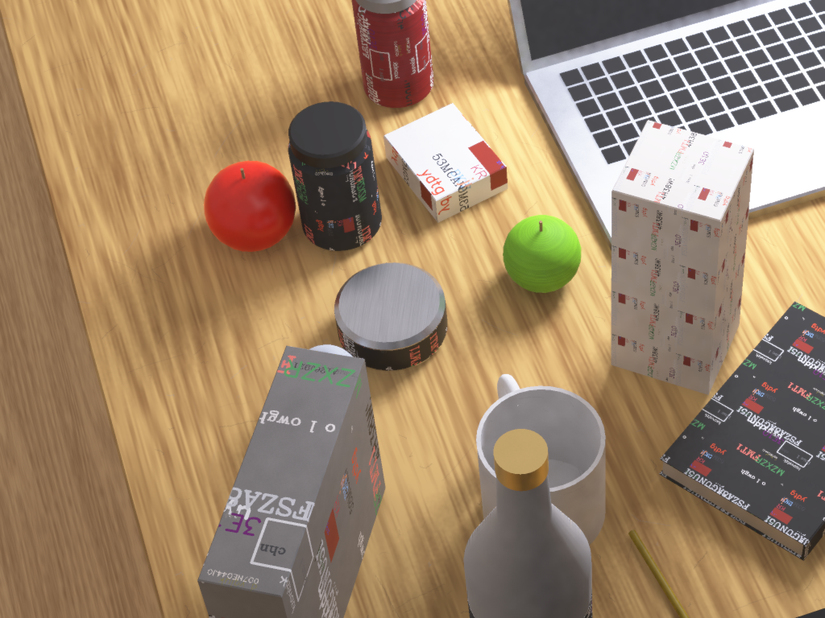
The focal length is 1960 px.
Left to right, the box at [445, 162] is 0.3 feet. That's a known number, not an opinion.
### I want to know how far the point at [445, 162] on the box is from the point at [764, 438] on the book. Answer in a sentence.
In the real scene, the point at [445, 162] on the box and the point at [764, 438] on the book are separated by 1.5 feet, point to point.

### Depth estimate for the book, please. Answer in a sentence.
The camera sees the book at a depth of 5.9 feet.

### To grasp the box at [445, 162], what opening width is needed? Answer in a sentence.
The box at [445, 162] measures 0.3 feet across.

